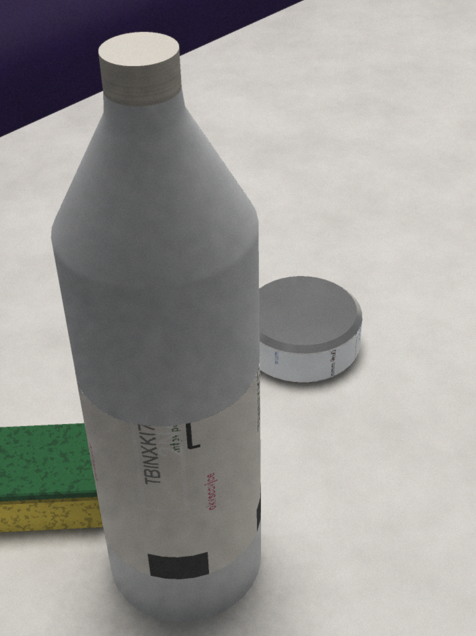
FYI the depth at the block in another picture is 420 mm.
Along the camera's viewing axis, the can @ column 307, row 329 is 645 mm out.
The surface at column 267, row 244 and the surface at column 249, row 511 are 339 mm apart.
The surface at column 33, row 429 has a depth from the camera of 577 mm.
